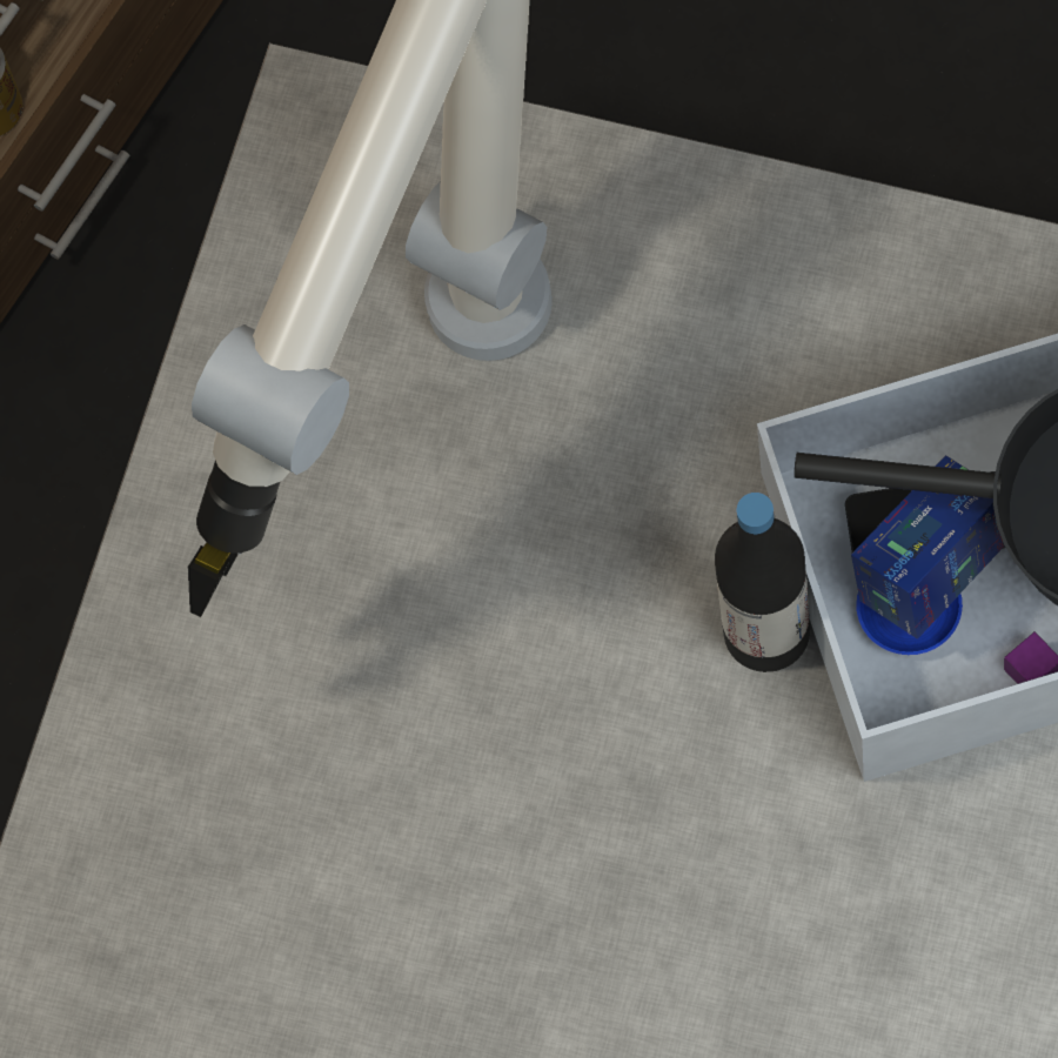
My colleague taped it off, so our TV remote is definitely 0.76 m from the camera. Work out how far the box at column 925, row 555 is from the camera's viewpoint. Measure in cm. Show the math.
Physical size: about 13.2 cm
Opposite edges: (872, 609), (977, 497)
Apparent size = sqrt((977 - 872)^2 + (609 - 497)^2) = 154 px
Focal length: about 4650 px
Depth = focal length * physical size / apparent size = 4650 * 13.2 / 154 = 398.6 cm
